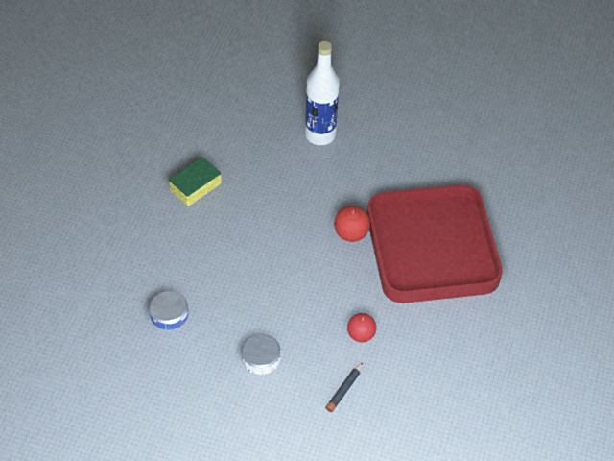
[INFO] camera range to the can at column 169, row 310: 2.76 metres
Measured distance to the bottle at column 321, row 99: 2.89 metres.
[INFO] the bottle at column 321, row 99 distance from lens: 2.89 metres
